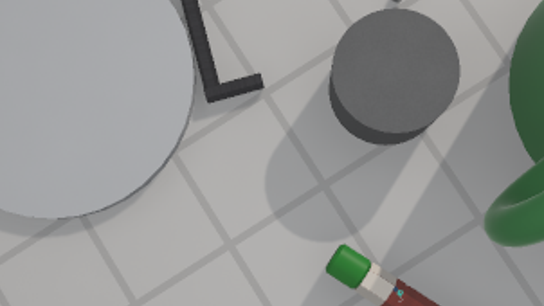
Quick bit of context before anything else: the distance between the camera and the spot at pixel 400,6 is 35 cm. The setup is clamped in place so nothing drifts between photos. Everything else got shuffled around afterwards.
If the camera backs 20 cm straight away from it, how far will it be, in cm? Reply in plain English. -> It works out to 55 cm.
